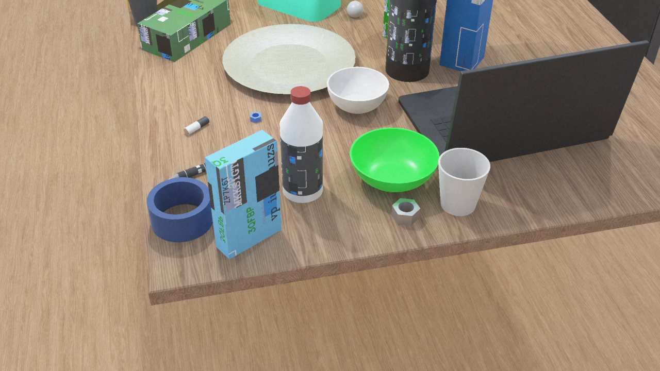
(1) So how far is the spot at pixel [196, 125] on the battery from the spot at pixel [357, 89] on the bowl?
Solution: 12 in
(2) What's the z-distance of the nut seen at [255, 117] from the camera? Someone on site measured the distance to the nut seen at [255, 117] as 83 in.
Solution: 83 in
